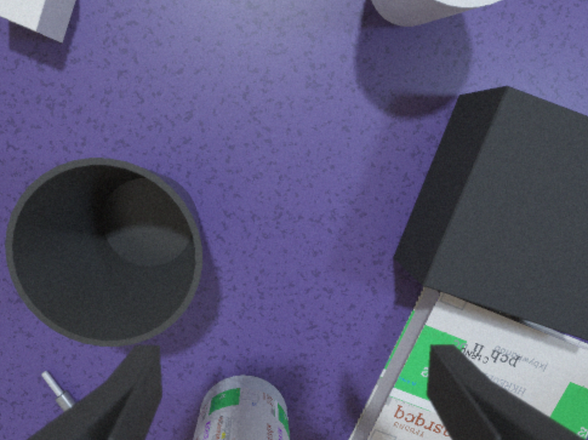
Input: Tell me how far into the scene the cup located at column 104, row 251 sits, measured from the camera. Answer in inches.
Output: 10.4
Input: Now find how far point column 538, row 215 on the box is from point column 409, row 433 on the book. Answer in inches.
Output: 6
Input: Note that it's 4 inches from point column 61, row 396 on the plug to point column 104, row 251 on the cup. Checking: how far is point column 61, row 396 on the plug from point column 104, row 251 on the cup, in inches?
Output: 4
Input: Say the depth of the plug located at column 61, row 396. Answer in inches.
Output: 11.1
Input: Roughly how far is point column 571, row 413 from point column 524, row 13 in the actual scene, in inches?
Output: 9.4
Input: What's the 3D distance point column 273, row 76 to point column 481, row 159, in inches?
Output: 4.7
